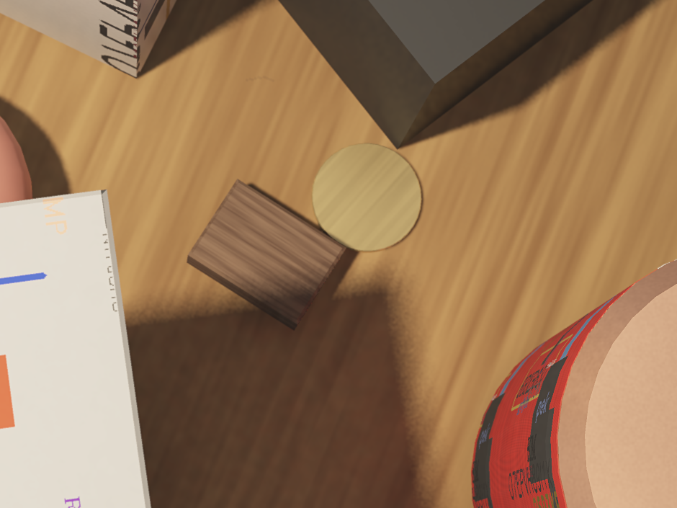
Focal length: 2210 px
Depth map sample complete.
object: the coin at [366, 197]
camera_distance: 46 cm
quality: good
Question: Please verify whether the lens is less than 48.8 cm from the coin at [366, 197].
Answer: yes

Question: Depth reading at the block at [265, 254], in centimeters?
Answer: 44.7 cm

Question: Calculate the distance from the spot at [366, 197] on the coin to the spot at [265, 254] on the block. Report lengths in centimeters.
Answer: 2.7 cm

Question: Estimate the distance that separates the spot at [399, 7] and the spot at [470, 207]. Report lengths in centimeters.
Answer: 6.8 cm

